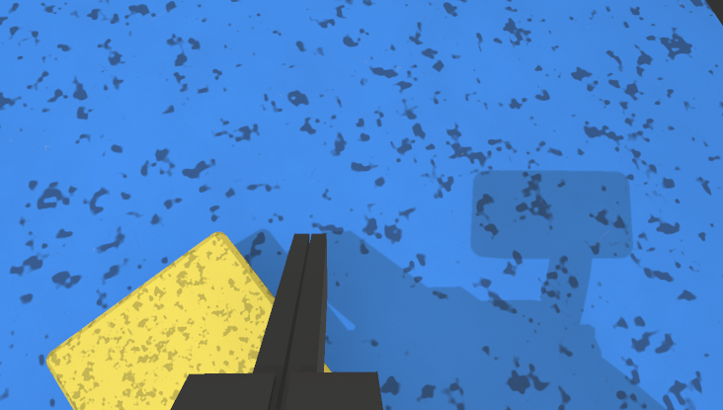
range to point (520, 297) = 0.182 meters
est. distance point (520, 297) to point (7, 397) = 0.199 meters
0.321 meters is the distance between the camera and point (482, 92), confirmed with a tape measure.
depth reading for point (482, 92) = 0.321 meters
